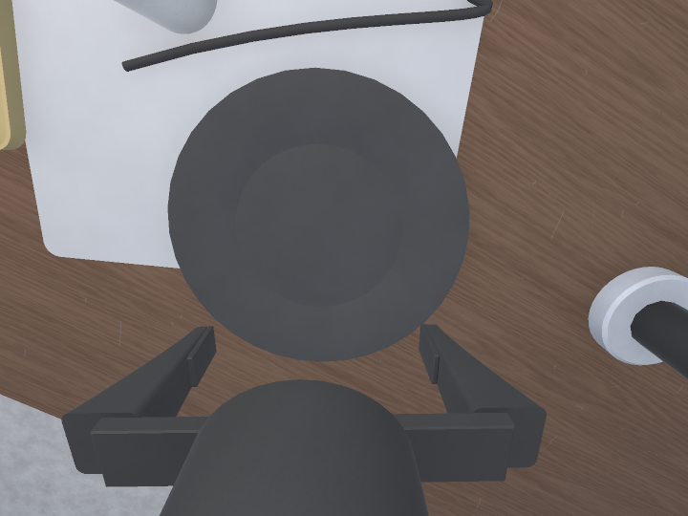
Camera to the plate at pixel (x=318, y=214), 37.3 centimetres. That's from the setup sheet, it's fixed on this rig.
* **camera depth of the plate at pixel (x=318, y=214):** 37.3 centimetres
